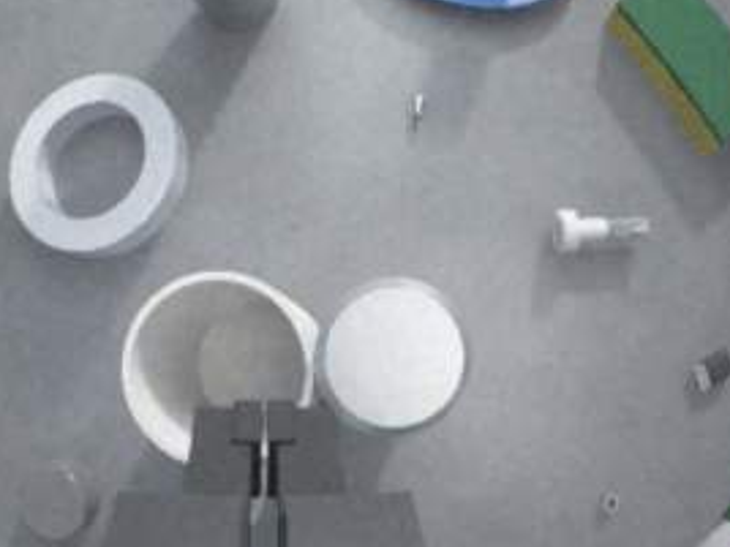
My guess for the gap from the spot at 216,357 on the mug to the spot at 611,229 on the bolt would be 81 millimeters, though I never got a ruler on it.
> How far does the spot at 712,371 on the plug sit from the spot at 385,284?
About 244 millimeters, straight-line.
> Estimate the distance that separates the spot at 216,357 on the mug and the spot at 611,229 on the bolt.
236 millimeters
